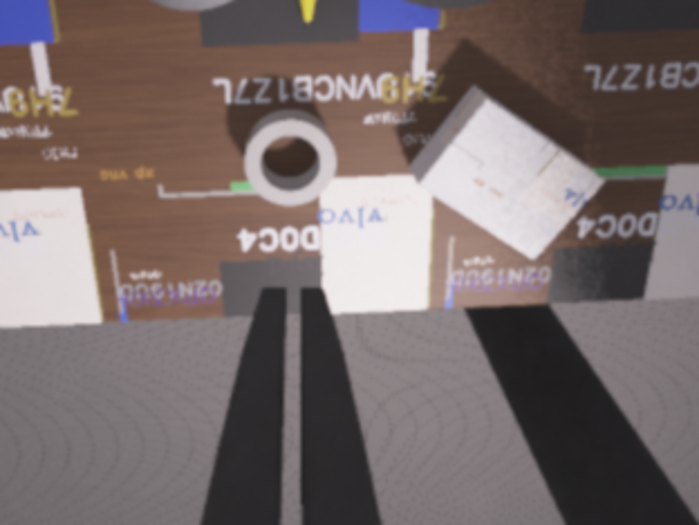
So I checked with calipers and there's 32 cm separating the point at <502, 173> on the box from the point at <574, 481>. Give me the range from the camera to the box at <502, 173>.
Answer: Roughly 34 cm.
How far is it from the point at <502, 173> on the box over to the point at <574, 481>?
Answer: 32 cm.
